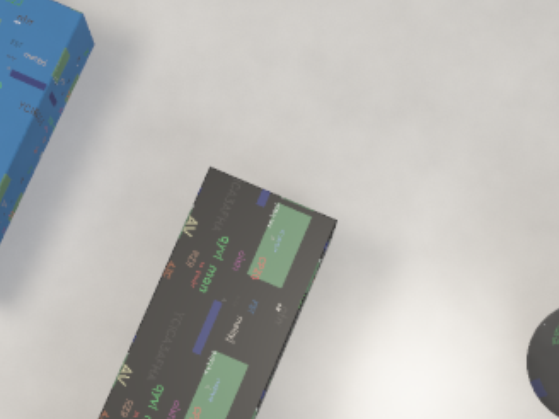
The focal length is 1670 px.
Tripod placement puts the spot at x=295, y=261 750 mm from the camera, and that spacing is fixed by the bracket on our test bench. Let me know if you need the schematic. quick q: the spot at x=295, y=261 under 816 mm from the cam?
yes
